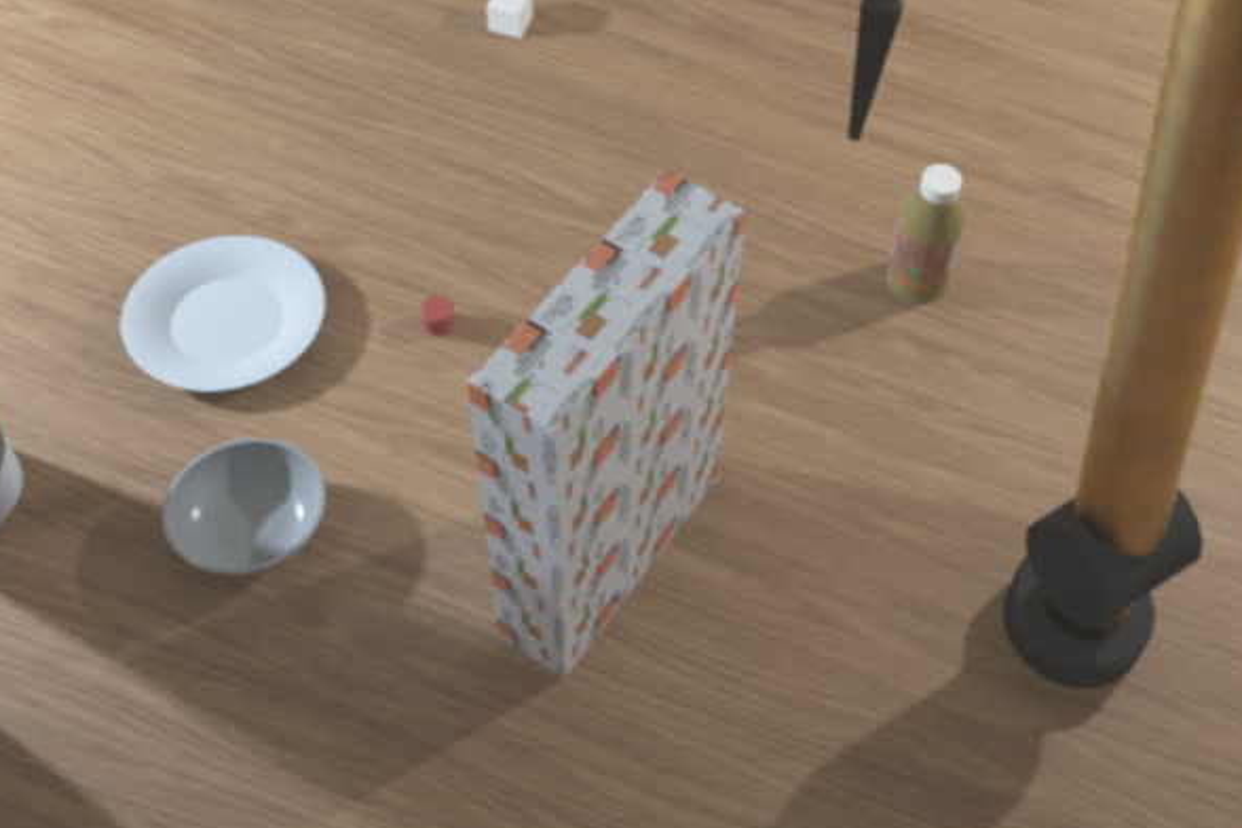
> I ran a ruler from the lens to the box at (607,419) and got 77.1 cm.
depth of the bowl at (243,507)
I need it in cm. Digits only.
96.1
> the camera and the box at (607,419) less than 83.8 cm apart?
Yes
